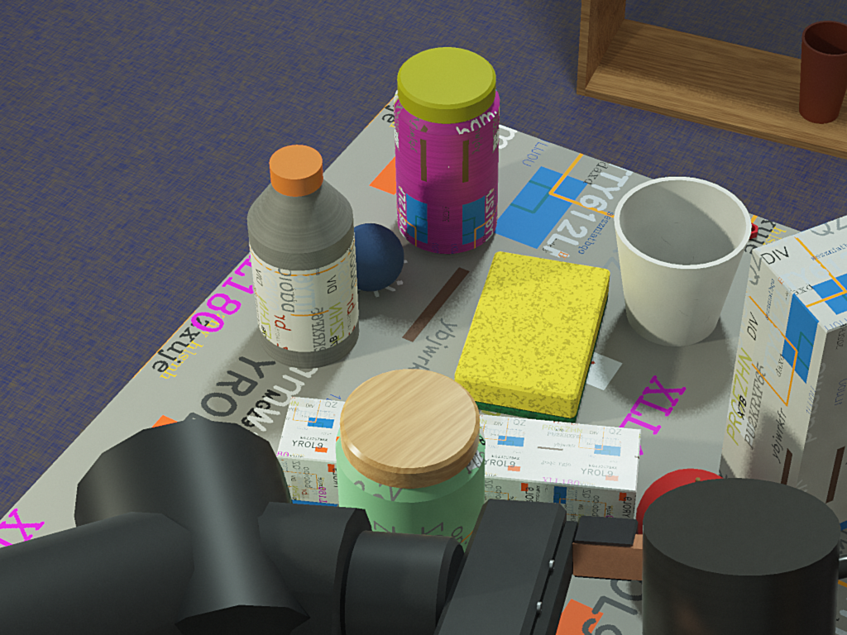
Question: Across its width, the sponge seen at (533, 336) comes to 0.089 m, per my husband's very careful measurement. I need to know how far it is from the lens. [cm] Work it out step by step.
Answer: True span ≈ 8.9 cm, as given
Edge pixels: (472, 320), (593, 352)
Apparent span = √((593 - 472)² + (352 - 320)²) = 125 px
Focal length ≈ 1900 px
Distance = focal length × true span / apparent span = 1900 × 8.9 / 125 = 135.3 cm
